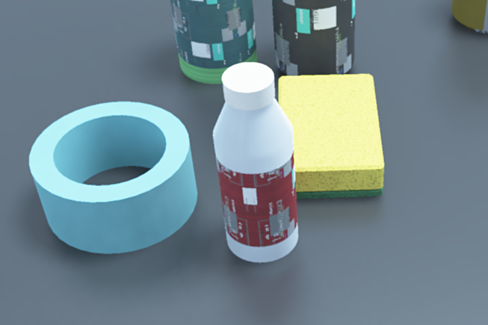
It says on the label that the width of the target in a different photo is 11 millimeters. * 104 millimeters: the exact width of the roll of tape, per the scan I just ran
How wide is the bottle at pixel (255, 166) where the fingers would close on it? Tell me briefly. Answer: 48 millimeters
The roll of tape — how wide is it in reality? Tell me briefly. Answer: You said it's 104 millimeters.
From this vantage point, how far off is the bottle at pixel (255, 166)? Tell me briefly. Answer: 537 millimeters.
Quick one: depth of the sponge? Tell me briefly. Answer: 651 millimeters from the camera.
